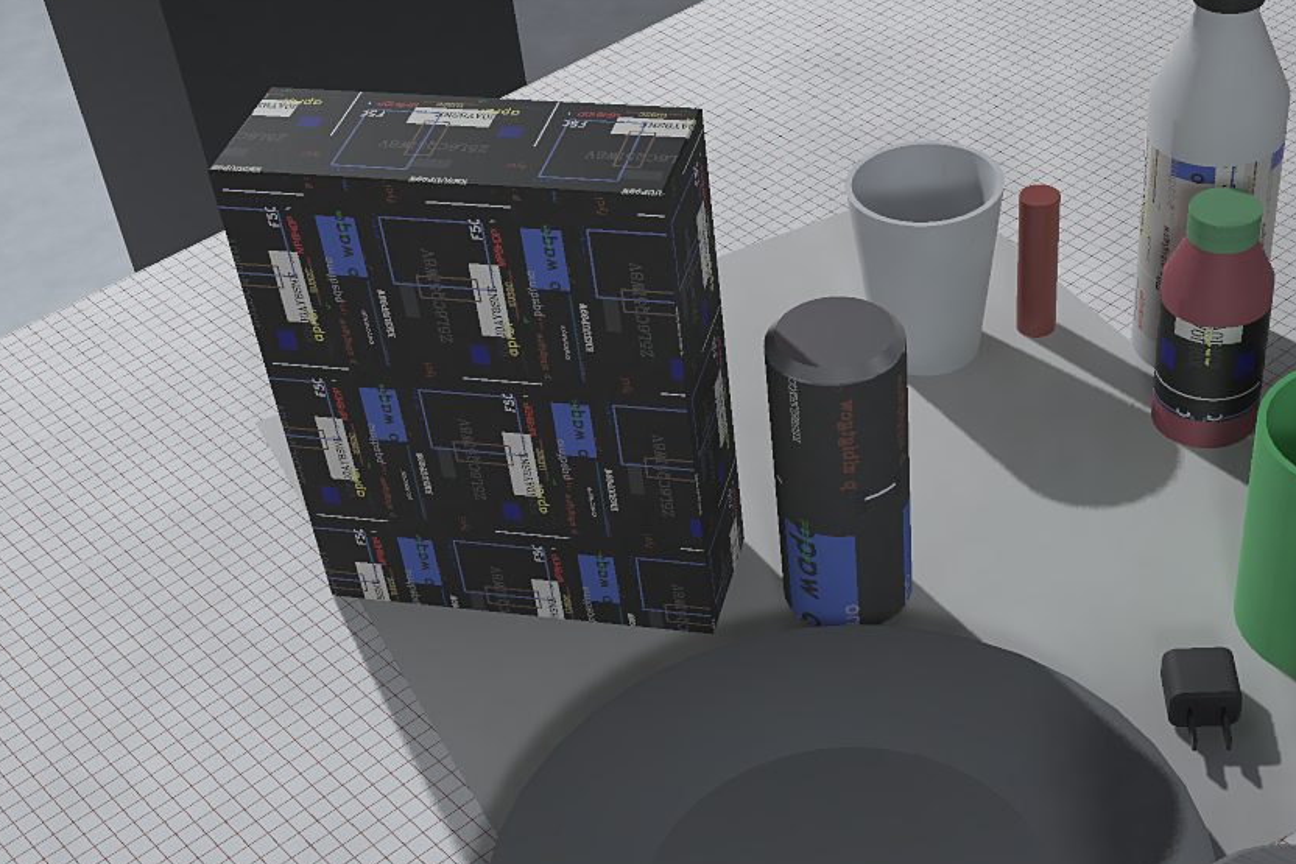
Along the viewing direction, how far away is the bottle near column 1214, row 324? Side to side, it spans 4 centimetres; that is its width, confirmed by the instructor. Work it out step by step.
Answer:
Actual span = 4.0 cm (as stated)
Opposite edges: (1159, 311), (1268, 324)
Span in the image = √((1268 − 1159)² + (324 − 311)²) = 110 px
Focal length ≈ 2010 px
Distance = focal length × actual span / span in the image = 2010 × 4.0 / 110 = 73.1 cm
